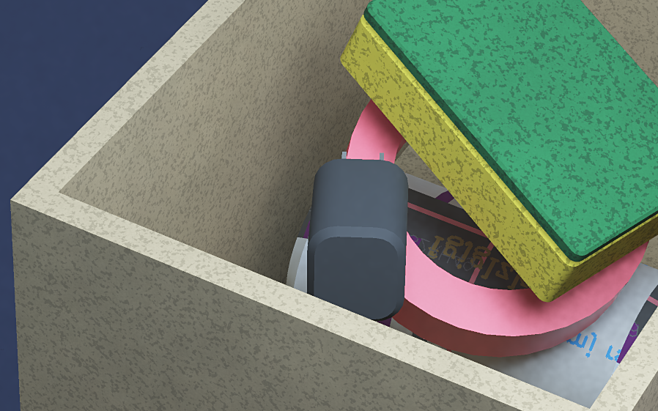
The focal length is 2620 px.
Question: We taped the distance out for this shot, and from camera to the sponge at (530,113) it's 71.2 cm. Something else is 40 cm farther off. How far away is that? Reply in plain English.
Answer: That comes to 111.2 cm.

